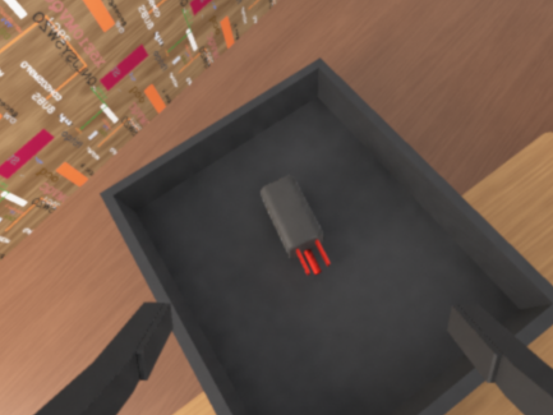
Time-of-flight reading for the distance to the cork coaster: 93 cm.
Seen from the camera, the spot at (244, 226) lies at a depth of 22.5 cm.
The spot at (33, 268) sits 23.3 cm from the camera.
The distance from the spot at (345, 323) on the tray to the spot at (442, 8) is 27.4 cm.
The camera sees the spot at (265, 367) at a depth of 19 cm.
